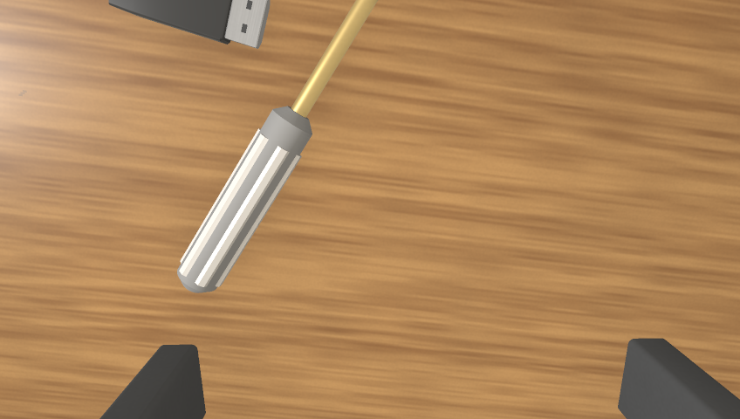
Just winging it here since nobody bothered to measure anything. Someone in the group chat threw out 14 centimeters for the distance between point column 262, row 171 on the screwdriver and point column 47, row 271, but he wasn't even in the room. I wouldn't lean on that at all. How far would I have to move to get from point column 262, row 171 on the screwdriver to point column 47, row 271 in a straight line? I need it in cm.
8.3 centimeters
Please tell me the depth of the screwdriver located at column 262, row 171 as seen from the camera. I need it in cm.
11.6 centimeters
